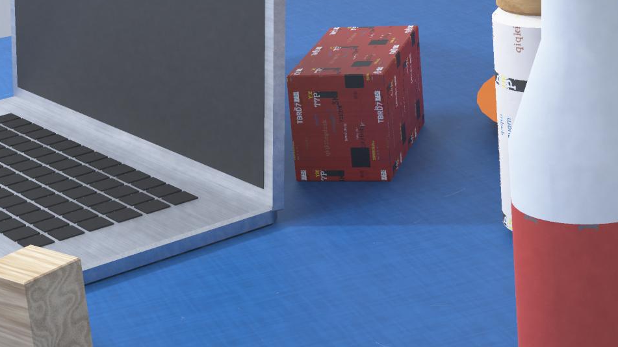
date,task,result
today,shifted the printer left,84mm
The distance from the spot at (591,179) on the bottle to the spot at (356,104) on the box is 408mm.
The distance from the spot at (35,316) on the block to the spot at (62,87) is 416mm.
